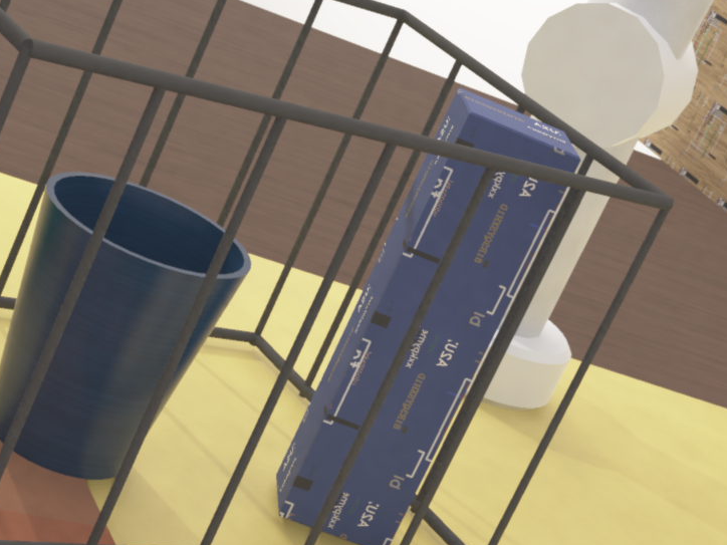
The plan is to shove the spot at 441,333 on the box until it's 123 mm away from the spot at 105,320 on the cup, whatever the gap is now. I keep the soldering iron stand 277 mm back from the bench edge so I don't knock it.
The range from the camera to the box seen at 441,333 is 750 mm.
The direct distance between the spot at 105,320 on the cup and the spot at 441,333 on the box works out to 135 mm.
